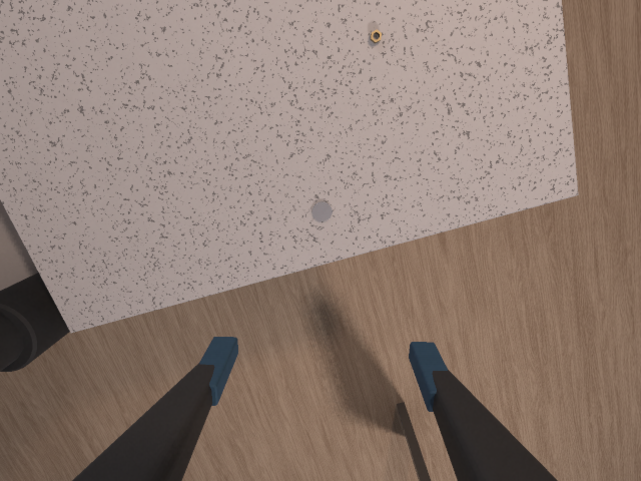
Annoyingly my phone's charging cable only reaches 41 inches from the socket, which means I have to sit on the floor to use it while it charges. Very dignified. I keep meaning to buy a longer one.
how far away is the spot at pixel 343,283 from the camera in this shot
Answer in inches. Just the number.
56
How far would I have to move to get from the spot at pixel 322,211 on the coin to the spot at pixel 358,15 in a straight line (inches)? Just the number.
7.6
